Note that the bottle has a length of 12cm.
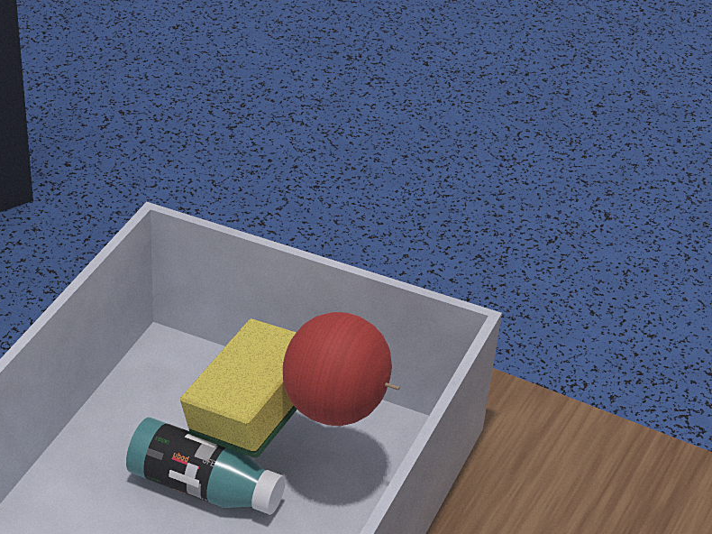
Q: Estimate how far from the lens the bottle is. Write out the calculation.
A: Physical span = 12.0 cm (your figure)
Edges: (131, 441), (281, 497)
Span in the image = sqrt((281 - 131)**2 + (497 - 441)**2) = 160 px
Focal length ~ 1580 px
Depth = focal length * physical span / span in the image = 1580 * 12.0 / 160 = 118.5 cm
